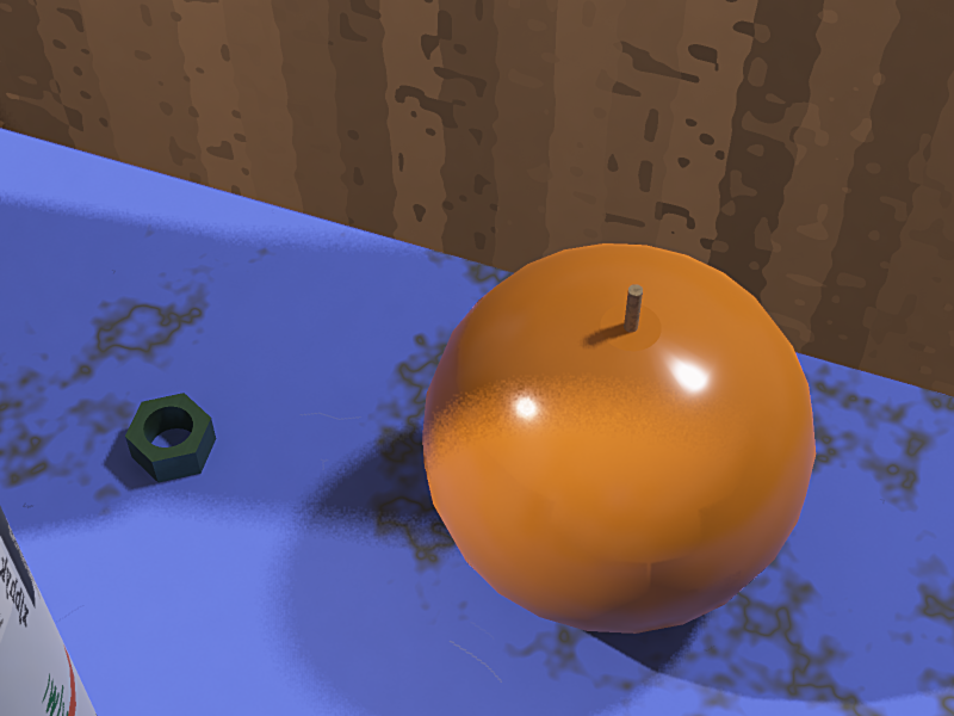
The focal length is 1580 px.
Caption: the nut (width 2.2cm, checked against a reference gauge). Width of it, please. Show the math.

Actual span ≈ 2.2 cm, as given
Answer: 2.2 cm
